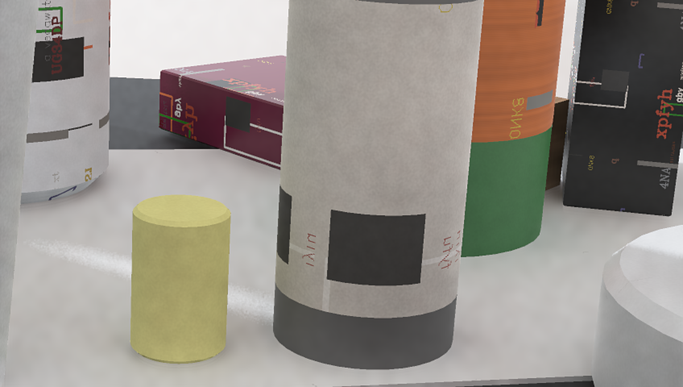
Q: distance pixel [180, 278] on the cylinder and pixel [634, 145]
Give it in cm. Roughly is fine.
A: ~22cm
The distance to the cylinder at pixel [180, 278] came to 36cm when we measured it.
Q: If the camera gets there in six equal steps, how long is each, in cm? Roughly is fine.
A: 6cm
